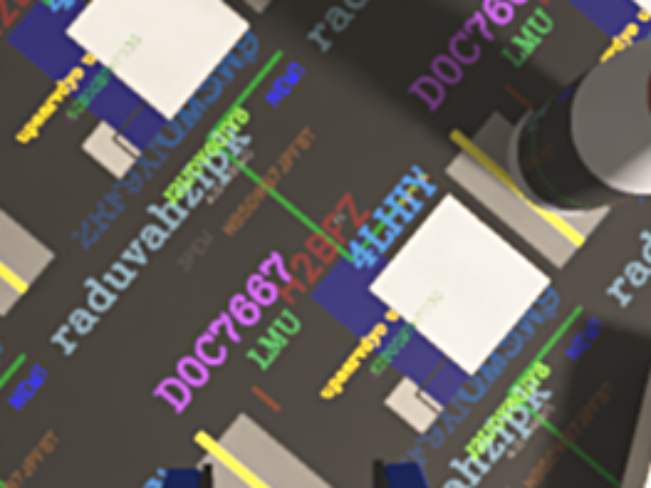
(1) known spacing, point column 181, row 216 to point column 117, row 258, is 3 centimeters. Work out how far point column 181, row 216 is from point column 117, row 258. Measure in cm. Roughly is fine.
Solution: 3 centimeters
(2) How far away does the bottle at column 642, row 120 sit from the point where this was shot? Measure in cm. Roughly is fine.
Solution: About 32 centimeters
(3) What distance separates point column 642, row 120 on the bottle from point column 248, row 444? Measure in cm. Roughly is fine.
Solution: About 20 centimeters
